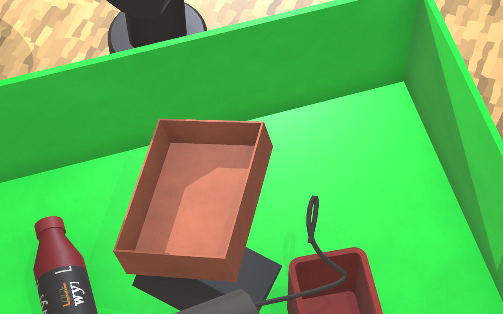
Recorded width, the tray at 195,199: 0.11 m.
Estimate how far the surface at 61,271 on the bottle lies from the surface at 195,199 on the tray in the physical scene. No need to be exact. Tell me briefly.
Straight line: 0.14 m.

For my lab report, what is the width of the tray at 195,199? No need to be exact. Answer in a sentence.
That's given as 0.11 m.

